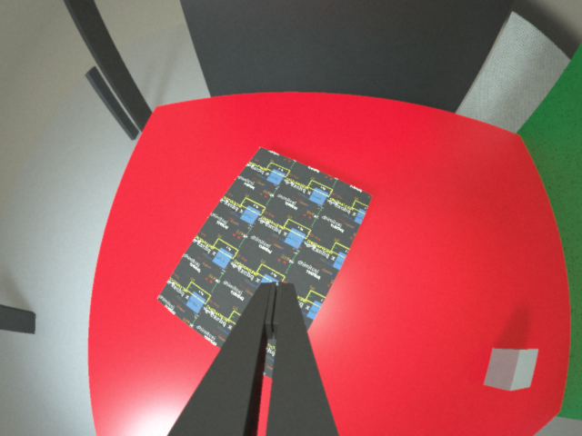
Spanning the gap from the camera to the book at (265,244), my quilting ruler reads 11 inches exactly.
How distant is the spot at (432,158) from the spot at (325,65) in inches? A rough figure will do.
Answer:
21
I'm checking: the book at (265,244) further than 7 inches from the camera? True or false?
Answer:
true
